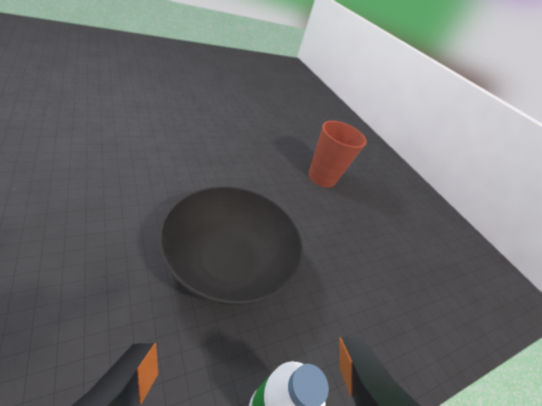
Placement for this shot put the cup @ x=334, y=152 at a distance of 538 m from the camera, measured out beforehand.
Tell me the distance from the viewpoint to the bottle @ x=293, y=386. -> around 221 mm
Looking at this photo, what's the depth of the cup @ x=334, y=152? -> It looks closer to 538 mm, so I'd double-check that 538 m.
